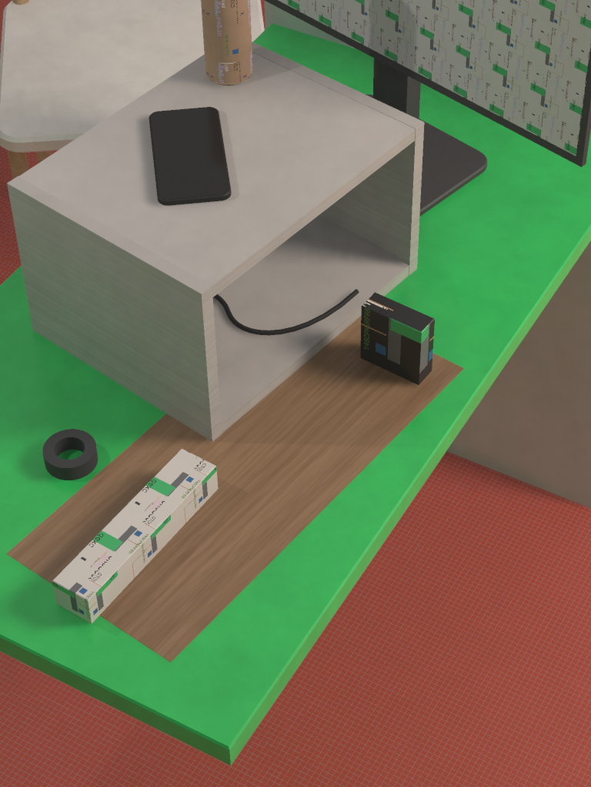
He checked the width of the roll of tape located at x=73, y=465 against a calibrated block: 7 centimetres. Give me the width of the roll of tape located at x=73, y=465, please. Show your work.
Actual size = 7.0 cm, as given
Answer: 7.0 cm
